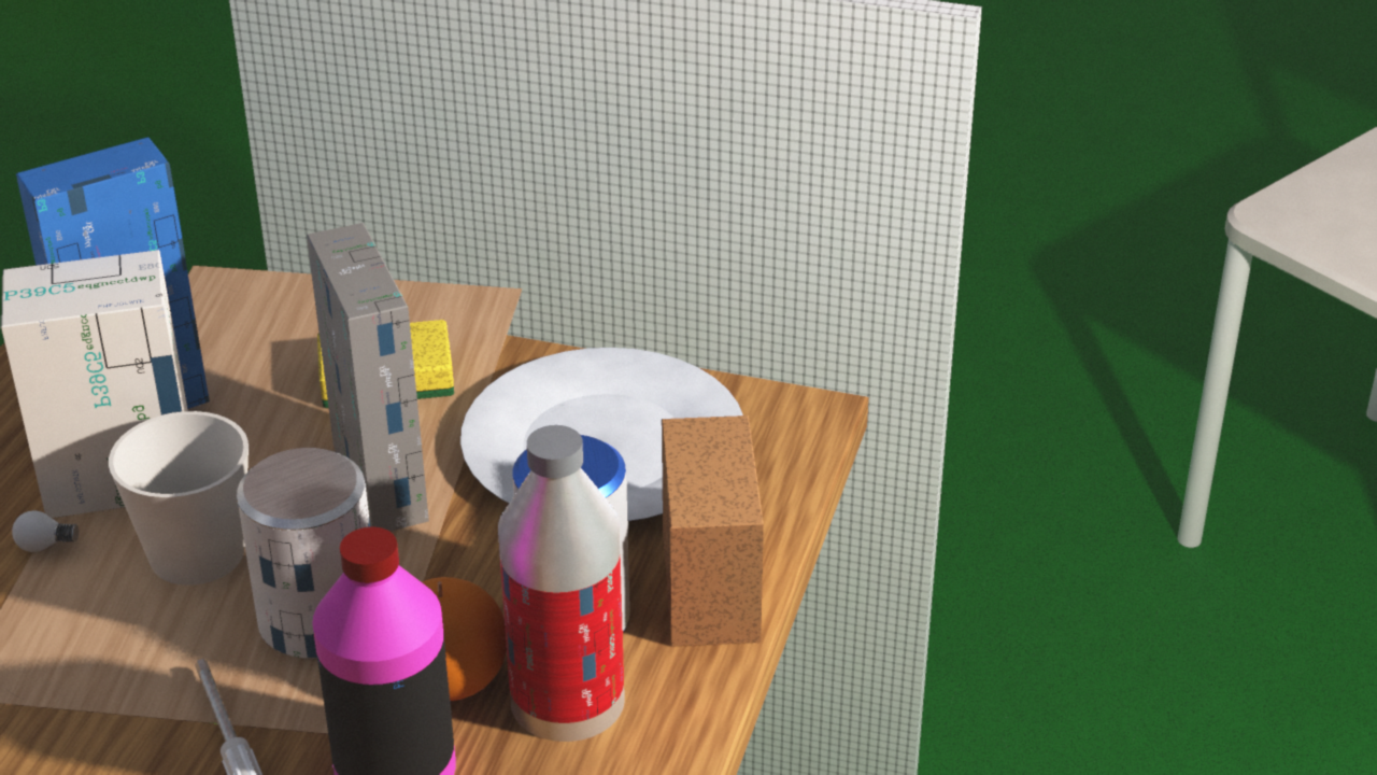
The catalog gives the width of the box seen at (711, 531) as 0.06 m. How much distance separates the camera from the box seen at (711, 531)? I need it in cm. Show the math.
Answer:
Actual span ≈ 6.0 cm, as given
Opposite edges: (663, 532), (762, 528)
Span in pixels = √((762 - 663)² + (532 - 528)²) = 99 px
Focal length ≈ 2190 px
Depth = focal length · actual span / span in pixels = 2190 · 6.0 / 99 = 132.7 cm
